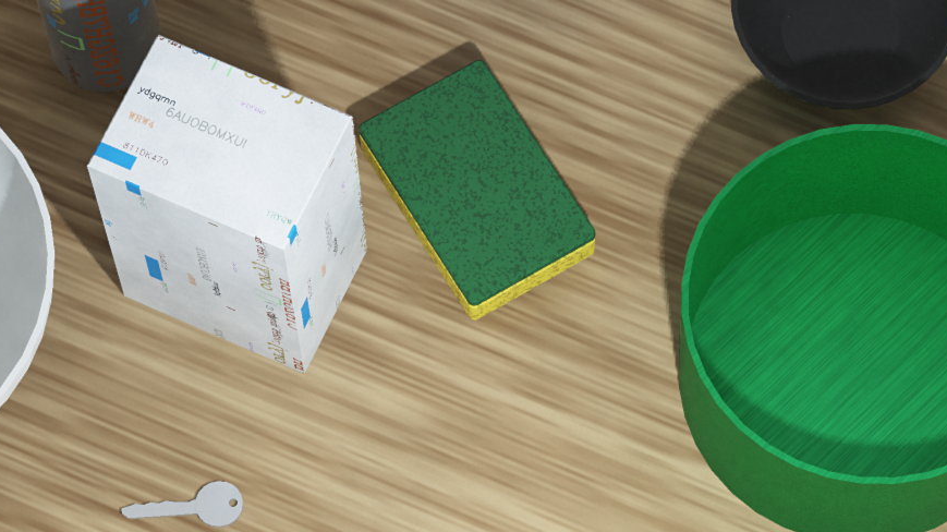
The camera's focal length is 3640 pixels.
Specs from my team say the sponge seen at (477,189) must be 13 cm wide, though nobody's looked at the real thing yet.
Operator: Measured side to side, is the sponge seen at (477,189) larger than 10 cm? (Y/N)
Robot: N.
